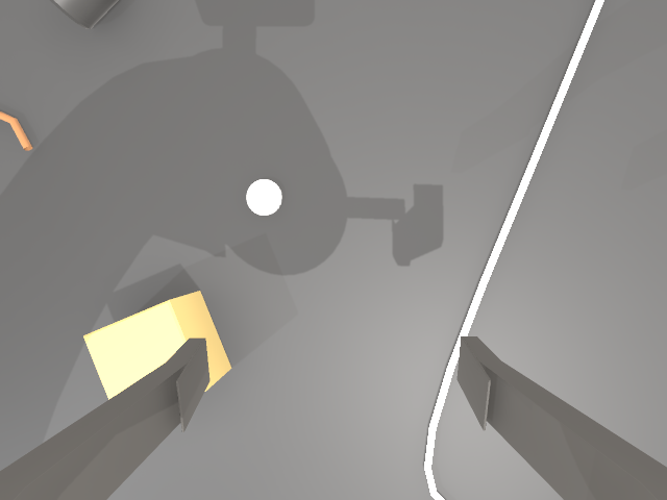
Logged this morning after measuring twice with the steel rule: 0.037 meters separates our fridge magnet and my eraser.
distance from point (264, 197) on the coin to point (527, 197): 0.151 meters
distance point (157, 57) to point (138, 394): 0.214 meters
